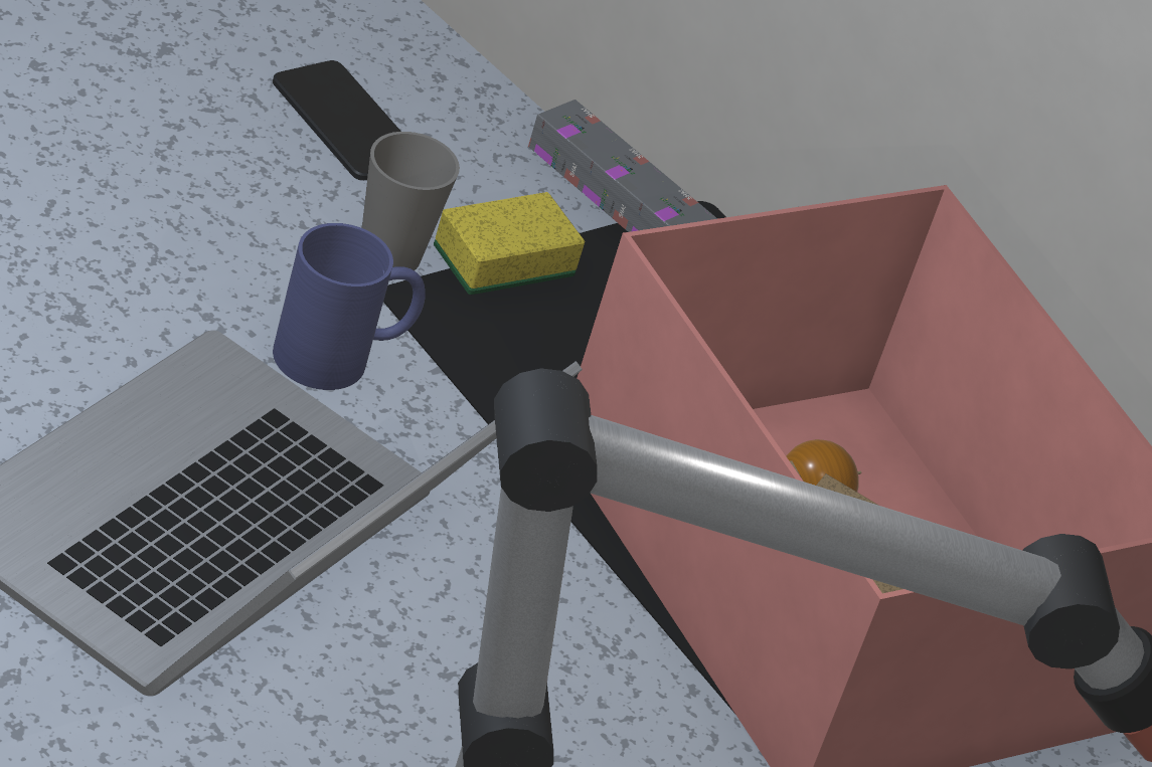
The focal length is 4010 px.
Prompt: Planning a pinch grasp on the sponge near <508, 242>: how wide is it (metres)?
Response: Looks like 0.08 m.

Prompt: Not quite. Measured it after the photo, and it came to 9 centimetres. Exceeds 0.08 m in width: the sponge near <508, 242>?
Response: yep

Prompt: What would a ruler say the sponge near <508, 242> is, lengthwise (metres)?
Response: 0.14 m.

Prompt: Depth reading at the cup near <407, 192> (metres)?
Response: It's 3.86 m away.

